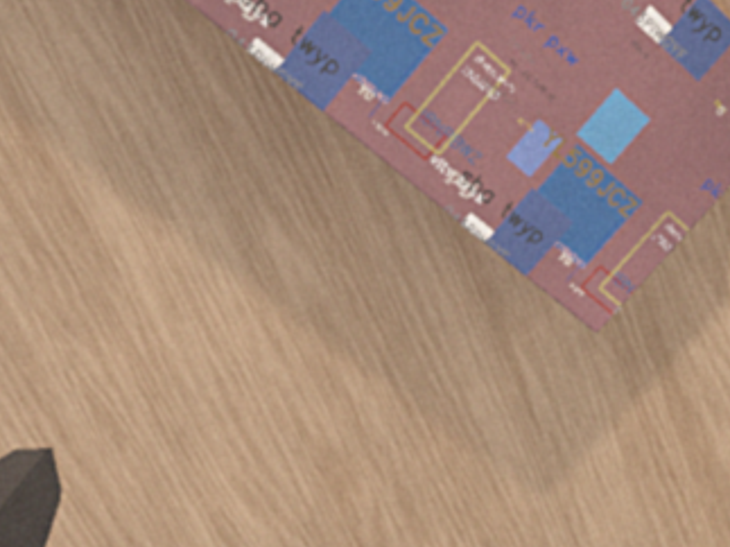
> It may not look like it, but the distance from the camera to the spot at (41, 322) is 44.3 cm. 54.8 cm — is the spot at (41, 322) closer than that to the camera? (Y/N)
Y.
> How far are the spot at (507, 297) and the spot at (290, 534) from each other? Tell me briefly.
It comes to 13.8 cm.
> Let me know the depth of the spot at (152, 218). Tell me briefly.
That's 43.3 cm.
